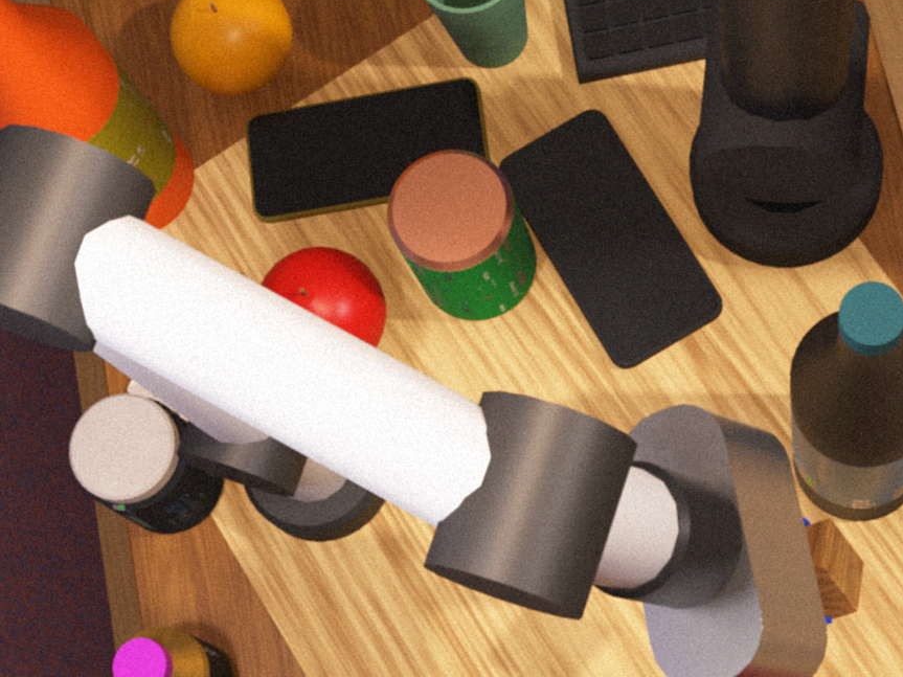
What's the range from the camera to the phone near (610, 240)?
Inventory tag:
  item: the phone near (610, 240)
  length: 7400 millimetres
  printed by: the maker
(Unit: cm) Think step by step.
7400 millimetres can't be right, so I'll go by the picture.
Physical size ≈ 15.9 cm
Edges: (546, 132), (674, 342)
Size in pixels = √((674 - 546)² + (342 - 132)²) = 246 px
Focal length ≈ 2010 px
Depth = focal length × physical size / size in pixels = 2010 × 15.9 / 246 = 129.9 cm
